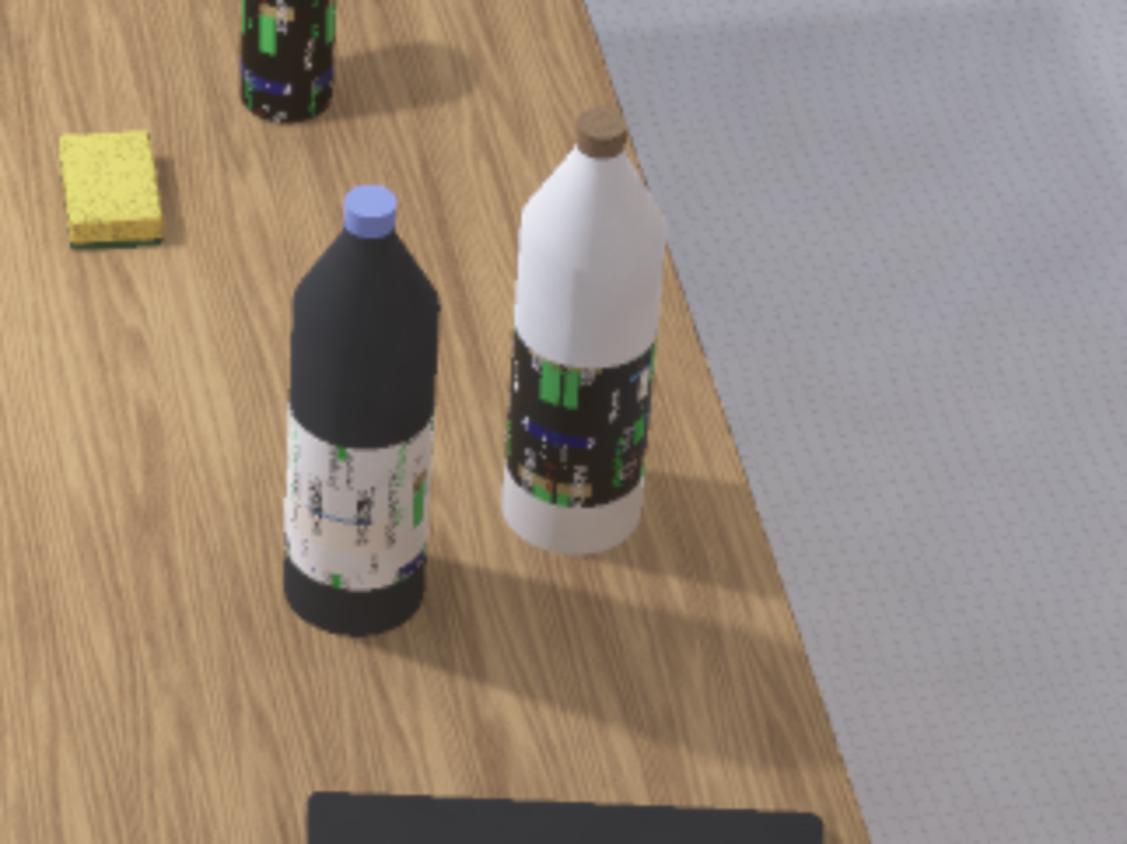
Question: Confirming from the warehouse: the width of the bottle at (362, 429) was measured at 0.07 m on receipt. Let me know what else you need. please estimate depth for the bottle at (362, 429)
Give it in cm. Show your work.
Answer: True size = 7.0 cm, as given
Endpoints: (292, 409), (432, 413)
Size in pixels = sqrt((432 - 292)^2 + (413 - 409)^2) = 140 px
Focal length: about 4830 px
Distance = focal length * true size / size in pixels = 4830 * 7.0 / 140 = 241.5 cm
